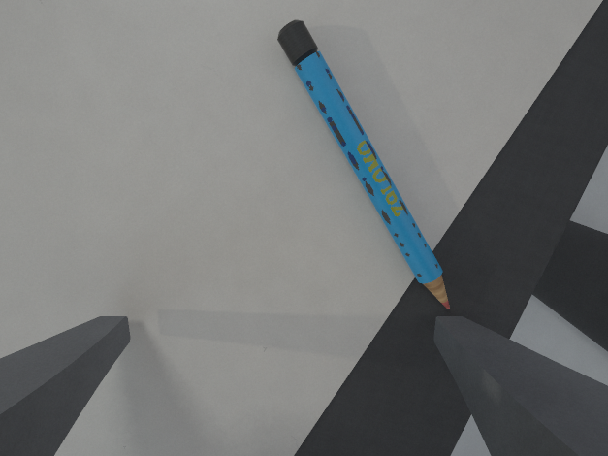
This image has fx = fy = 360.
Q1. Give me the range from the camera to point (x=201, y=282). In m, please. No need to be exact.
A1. About 0.11 meters

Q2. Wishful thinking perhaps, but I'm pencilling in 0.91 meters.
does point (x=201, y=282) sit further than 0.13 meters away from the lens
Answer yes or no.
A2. No

